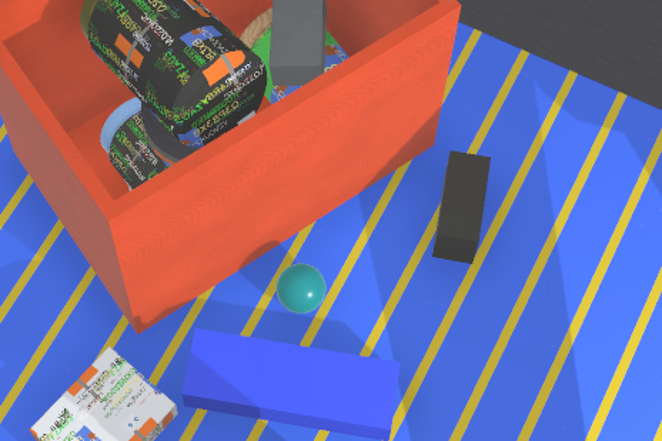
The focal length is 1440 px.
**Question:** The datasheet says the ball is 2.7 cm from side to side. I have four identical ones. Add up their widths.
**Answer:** Going by the figure you gave, it's 10.8 cm.

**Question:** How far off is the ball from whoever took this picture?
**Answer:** 82.4 cm from the camera.

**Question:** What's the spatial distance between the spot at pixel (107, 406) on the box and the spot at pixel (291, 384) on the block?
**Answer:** I get 10.3 cm.

